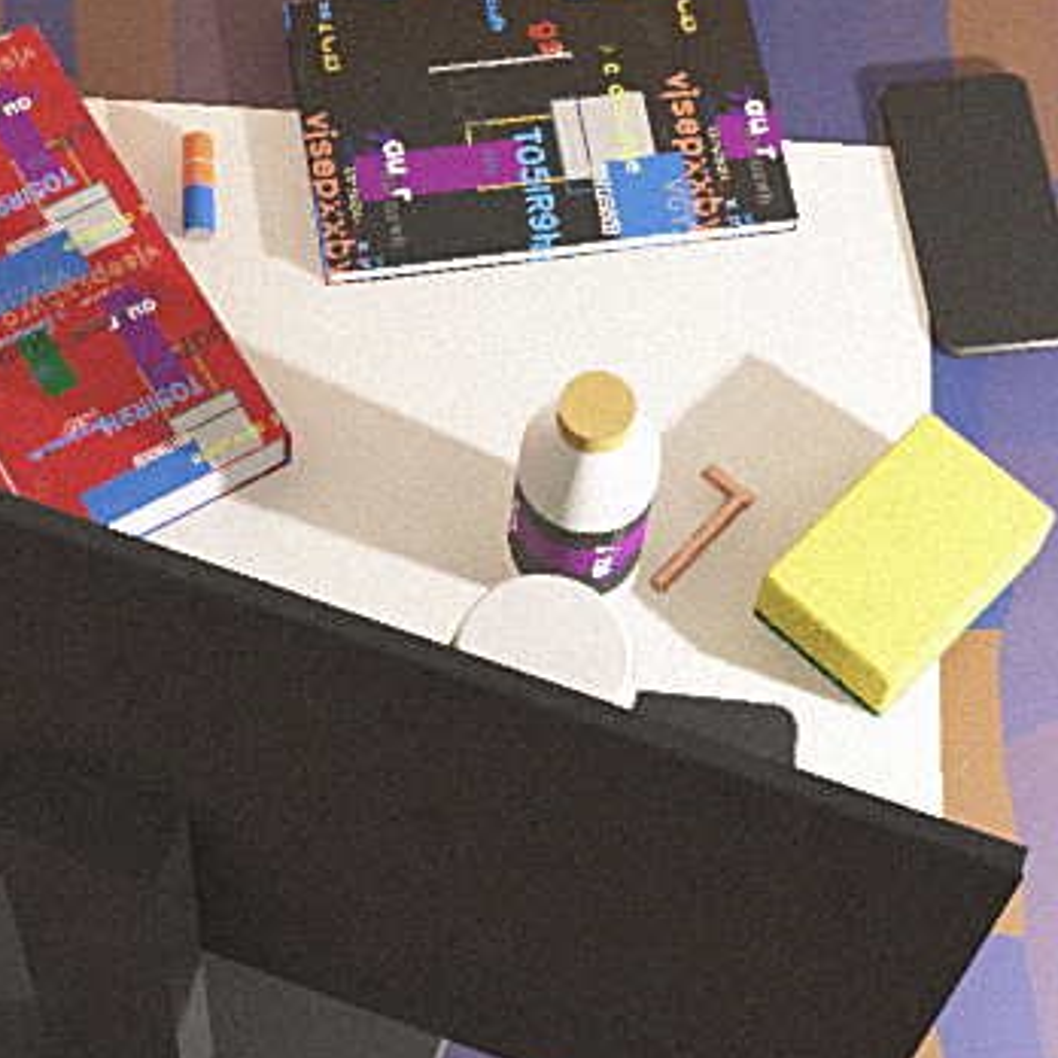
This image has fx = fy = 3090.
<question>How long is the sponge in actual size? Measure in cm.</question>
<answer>11.3 centimeters</answer>
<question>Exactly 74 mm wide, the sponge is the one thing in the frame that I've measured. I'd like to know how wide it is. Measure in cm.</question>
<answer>7.4 centimeters</answer>
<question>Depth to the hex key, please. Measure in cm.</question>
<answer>130.1 centimeters</answer>
